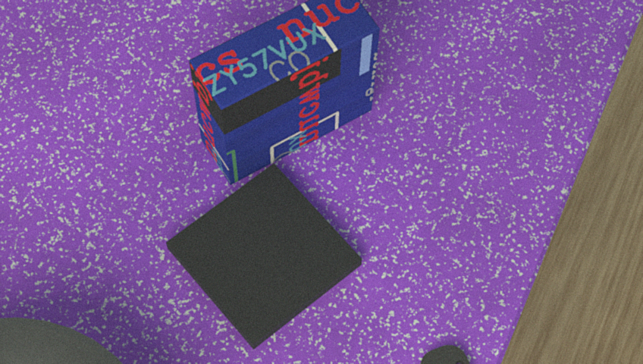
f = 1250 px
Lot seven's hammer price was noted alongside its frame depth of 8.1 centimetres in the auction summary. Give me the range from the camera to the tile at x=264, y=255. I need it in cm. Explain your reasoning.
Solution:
Real span ≈ 6.6 cm
Edge pixels: (208, 297), (318, 210)
Apparent span = √((318 - 208)² + (297 - 210)²) = 140 px
Depth = focal length × real span / apparent span = 1250 × 6.6 / 140 = 58.9 cm
